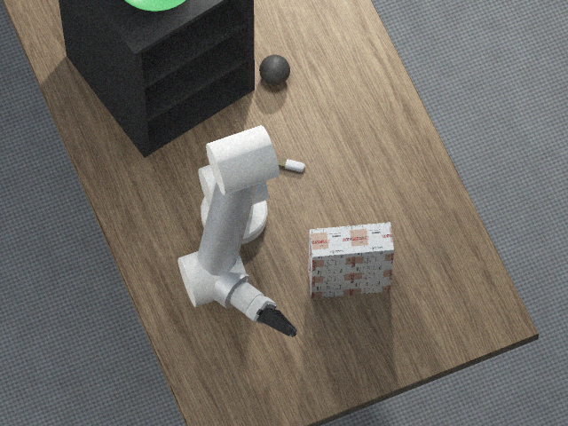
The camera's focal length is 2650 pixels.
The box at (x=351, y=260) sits 18 ft from the camera.
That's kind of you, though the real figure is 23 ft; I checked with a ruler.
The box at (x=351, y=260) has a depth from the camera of 23 ft.
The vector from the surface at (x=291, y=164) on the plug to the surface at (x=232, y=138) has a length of 2 ft.
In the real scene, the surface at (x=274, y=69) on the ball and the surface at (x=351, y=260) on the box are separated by 2 ft, point to point.
